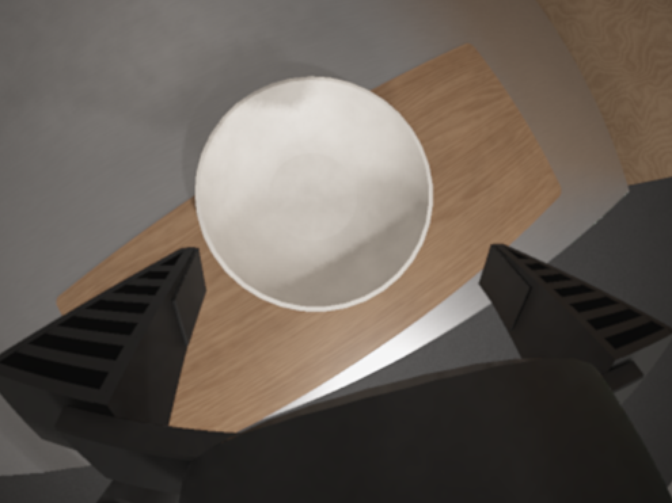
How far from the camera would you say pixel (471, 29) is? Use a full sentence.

Along the camera's viewing axis, pixel (471, 29) is 12.2 inches out.

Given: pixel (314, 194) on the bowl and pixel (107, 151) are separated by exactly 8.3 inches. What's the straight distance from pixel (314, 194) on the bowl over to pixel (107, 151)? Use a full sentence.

The segment joining pixel (314, 194) on the bowl and pixel (107, 151) has a length of 8.3 inches.

